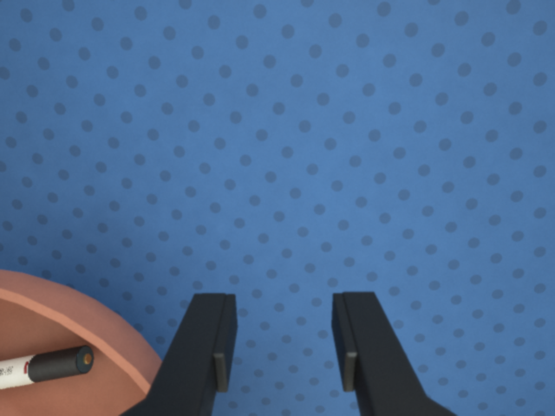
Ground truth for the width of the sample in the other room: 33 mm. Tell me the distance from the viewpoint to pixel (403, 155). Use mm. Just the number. 120
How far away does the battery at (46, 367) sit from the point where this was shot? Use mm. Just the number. 139
